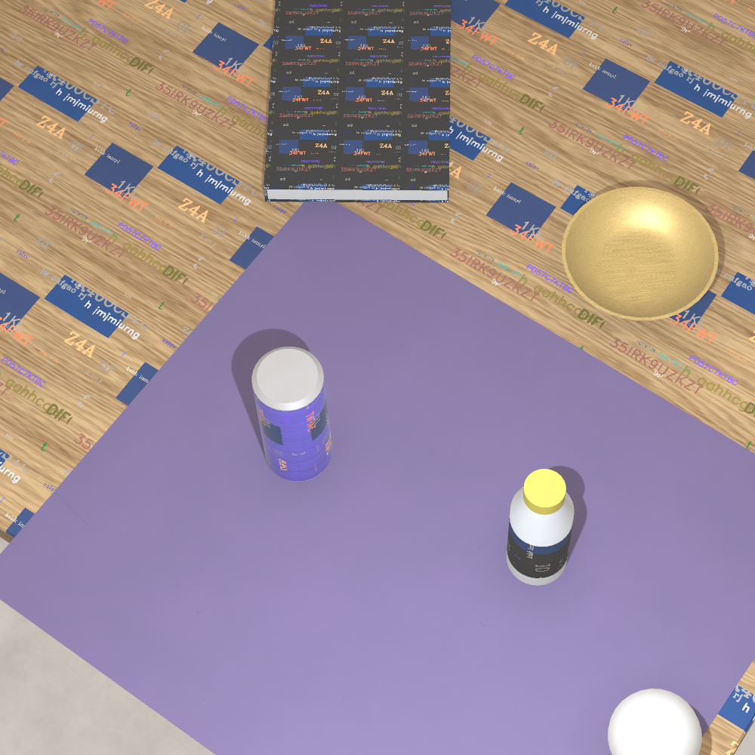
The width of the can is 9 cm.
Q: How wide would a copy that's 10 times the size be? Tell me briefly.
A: That comes to 90 cm.
